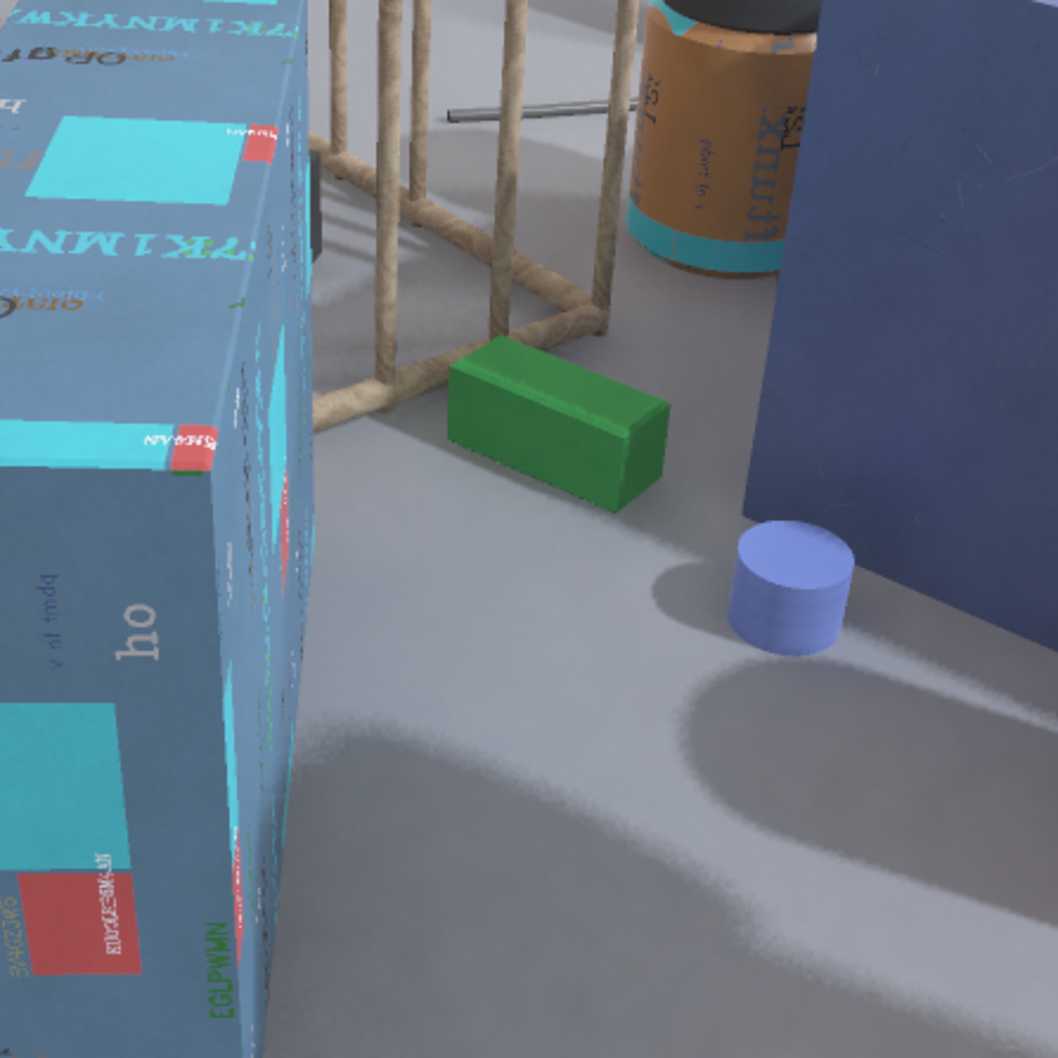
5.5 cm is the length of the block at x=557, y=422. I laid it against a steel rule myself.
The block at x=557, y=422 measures 2.8 cm across.
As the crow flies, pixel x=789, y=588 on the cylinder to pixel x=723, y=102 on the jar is 18 cm.
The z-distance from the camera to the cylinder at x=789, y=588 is 34.5 cm.
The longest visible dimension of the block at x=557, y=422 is 5.5 cm.
